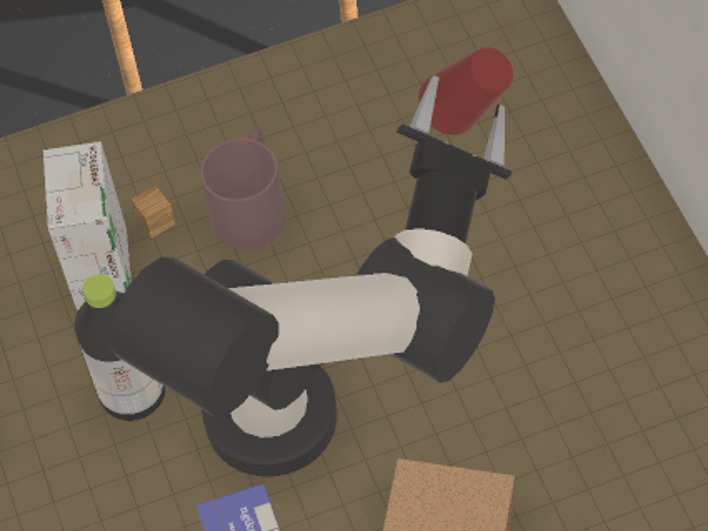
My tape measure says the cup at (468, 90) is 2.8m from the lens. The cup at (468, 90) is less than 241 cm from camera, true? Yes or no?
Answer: No.
